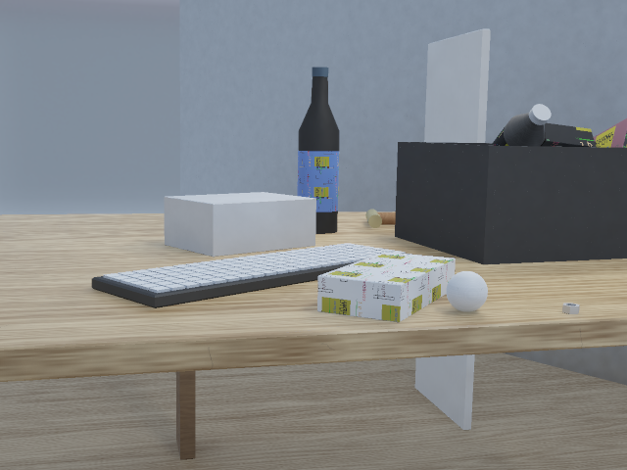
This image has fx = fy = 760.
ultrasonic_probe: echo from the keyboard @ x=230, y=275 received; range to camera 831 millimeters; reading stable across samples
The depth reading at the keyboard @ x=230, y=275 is 831 millimeters.
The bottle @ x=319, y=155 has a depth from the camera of 1288 millimeters.
